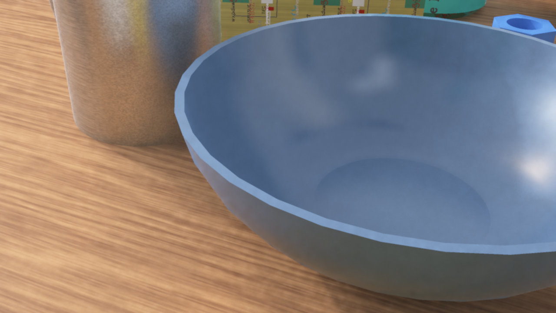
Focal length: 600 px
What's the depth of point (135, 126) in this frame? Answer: 25.2 cm or so.
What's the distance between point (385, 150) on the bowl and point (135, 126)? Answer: About 10.6 cm.
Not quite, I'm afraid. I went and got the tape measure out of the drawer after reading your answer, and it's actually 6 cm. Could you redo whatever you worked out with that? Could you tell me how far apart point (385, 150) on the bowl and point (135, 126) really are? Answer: According to the information above, 6 cm.
